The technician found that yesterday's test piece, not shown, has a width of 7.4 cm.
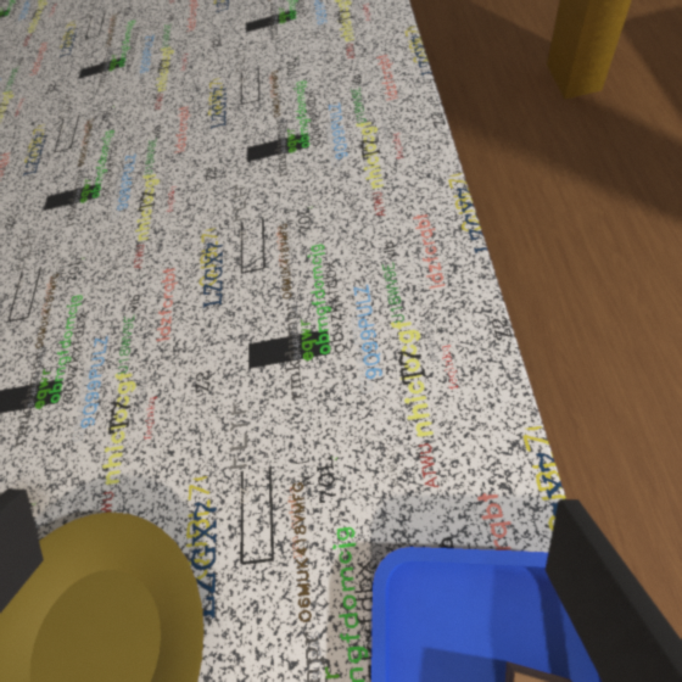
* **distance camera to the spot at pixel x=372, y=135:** 42.6 cm
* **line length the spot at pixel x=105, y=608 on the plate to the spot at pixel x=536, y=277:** 108.1 cm
